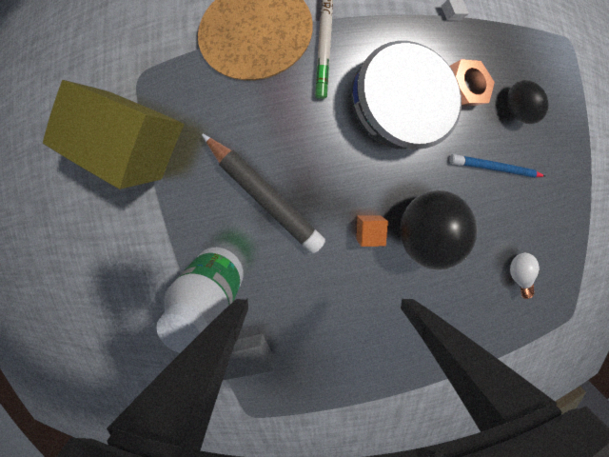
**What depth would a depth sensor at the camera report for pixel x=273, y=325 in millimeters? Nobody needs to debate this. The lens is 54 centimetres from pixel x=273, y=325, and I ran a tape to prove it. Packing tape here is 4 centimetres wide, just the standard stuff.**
The answer is 540 mm.

